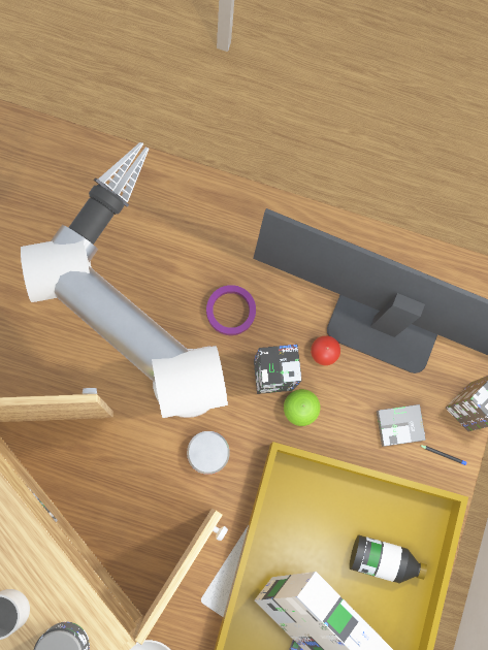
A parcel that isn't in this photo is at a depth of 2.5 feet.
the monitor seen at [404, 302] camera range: 6.7 feet.
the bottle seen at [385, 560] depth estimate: 7.1 feet.
